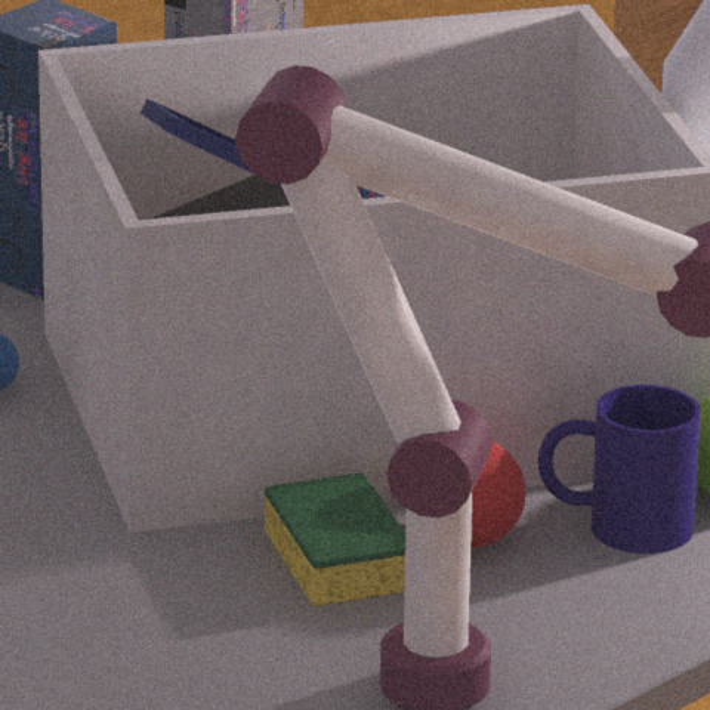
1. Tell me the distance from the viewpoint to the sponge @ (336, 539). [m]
2.72 m.
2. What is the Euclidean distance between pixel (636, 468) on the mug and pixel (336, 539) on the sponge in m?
0.2 m.
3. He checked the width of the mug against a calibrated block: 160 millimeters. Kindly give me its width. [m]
0.16 m.
